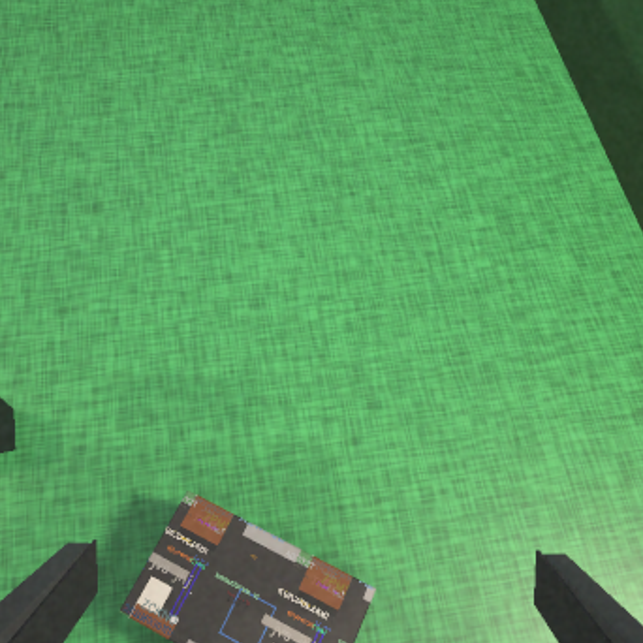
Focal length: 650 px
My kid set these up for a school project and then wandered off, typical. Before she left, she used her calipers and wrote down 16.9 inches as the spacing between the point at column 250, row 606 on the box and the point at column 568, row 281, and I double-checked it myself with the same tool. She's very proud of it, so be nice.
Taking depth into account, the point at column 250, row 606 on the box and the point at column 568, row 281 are 16.9 inches apart.
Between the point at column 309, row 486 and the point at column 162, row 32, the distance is 21.9 inches.
